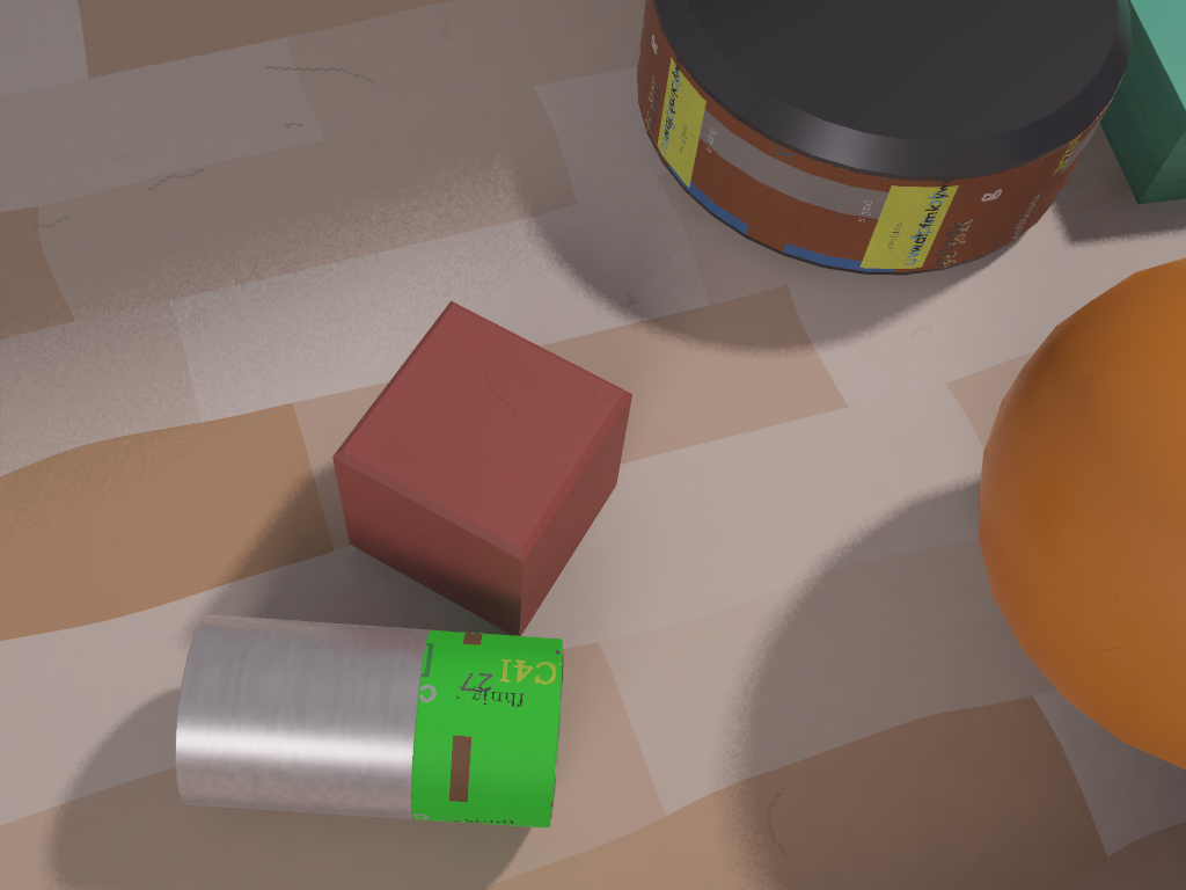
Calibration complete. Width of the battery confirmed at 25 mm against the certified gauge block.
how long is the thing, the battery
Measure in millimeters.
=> It's 49 mm long.
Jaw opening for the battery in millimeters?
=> Using the given value, 25 mm.
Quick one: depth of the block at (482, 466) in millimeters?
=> Depth: 196 mm.
